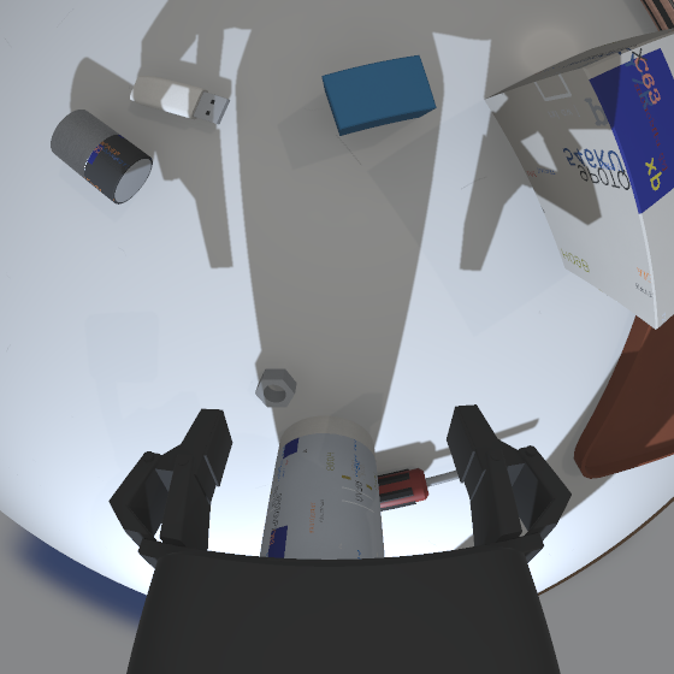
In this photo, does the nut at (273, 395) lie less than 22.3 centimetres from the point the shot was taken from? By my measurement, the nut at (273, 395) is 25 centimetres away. nope
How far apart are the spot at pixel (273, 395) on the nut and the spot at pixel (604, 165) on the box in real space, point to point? 25.2 centimetres
